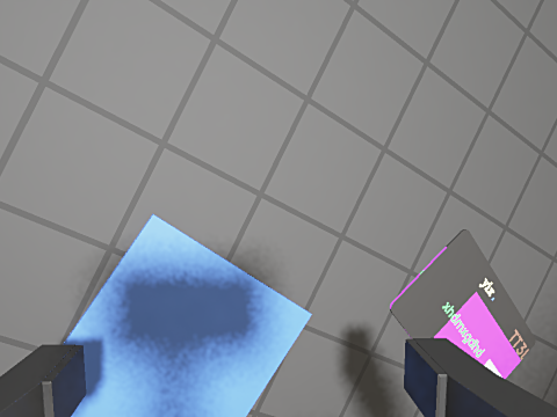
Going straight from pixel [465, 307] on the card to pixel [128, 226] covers 16.3 centimeters.
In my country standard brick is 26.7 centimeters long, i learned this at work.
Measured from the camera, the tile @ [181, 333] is 14.4 centimeters away.
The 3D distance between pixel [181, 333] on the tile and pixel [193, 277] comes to 2.2 centimeters.
